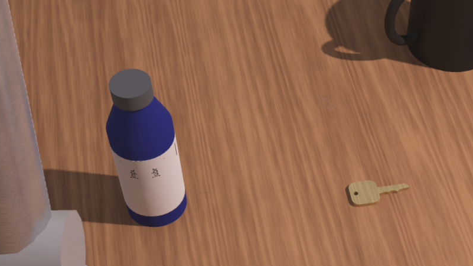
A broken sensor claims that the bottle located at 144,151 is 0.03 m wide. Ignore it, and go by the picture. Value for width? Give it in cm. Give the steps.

Depth ≈ 65.4 cm
Edge pixels: (113, 155), (175, 139)
Size in pixels = sqrt((175 - 113)^2 + (155 - 139)^2) = 64 px
Focal length ≈ 860 px
Real size = depth * size in pixels / focal length = 65.4 * 64 / 860 = 4.9 cm
